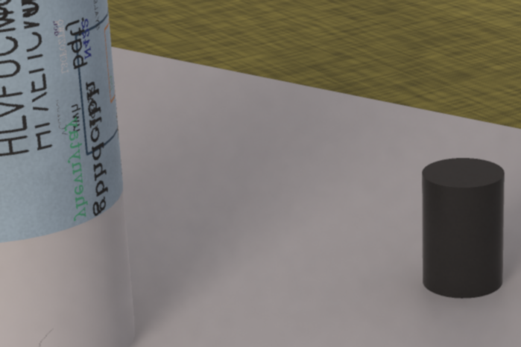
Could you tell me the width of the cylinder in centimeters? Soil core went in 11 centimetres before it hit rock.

2.1

